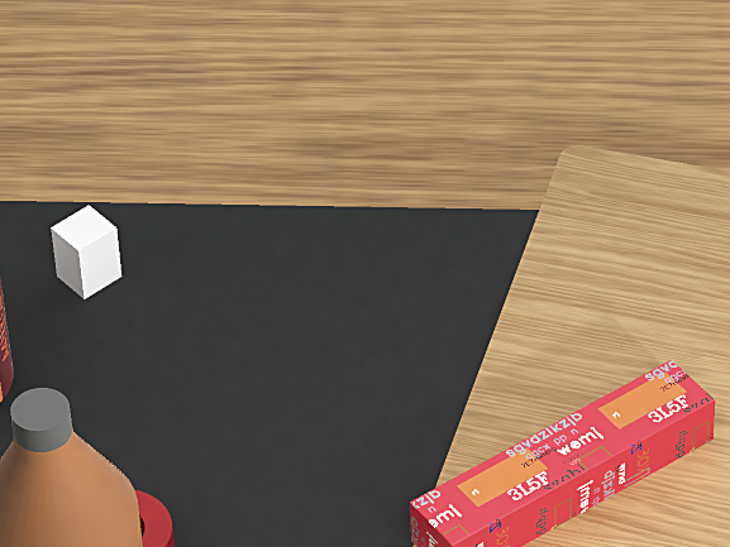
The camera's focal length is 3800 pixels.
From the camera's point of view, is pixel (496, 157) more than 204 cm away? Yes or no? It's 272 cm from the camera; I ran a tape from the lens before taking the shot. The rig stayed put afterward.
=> Yes.
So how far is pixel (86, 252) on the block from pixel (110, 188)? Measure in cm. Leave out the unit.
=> 95
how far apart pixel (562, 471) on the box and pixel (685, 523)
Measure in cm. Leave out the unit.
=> 6
